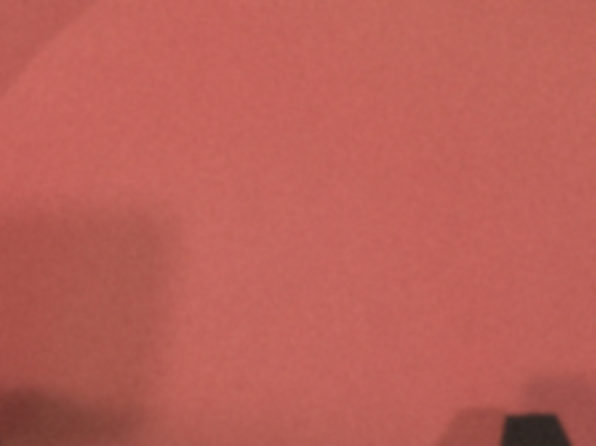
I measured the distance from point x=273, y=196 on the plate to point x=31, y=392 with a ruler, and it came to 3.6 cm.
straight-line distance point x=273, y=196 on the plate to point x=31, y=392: 3.6 cm
